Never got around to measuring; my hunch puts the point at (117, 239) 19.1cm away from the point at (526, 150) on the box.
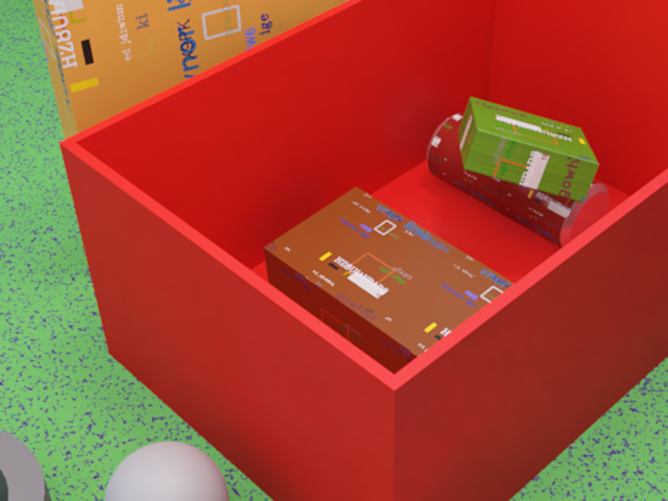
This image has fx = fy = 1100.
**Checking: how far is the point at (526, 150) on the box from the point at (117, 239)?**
~26.6cm

